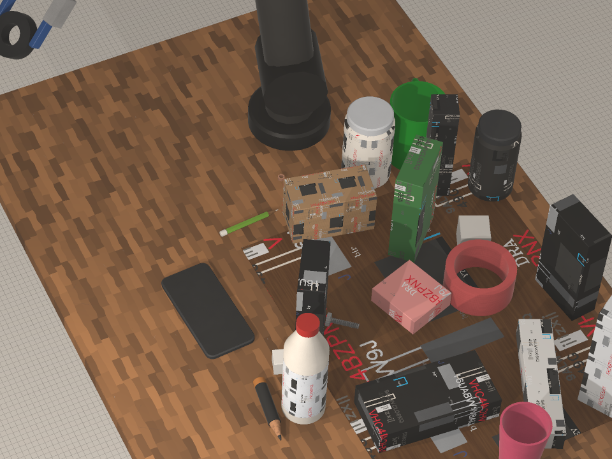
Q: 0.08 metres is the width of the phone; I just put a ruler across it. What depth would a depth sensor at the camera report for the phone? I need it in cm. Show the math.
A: Physical span: about 8.0 cm (as stated)
Edge pixels: (186, 324), (229, 297)
Apparent span = sqrt((229 - 186)^2 + (324 - 297)^2) = 51 px
Focal length: about 1950 px
Depth = focal length * physical span / apparent span = 1950 * 8.0 / 51 = 305.9 cm
